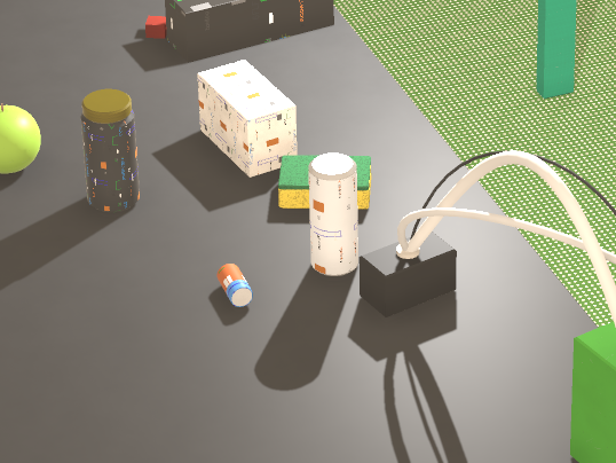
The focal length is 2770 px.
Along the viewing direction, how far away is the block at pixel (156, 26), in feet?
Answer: Seen from the camera, the block at pixel (156, 26) lies at a depth of 11.6ft.
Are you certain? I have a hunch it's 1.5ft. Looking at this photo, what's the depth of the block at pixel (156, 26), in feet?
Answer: The camera depth at the block at pixel (156, 26) is 11.6ft.
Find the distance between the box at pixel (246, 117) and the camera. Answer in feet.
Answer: The box at pixel (246, 117) has a depth from the camera of 10.6ft.
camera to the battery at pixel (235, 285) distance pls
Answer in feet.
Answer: The battery at pixel (235, 285) sits 10ft from the camera.
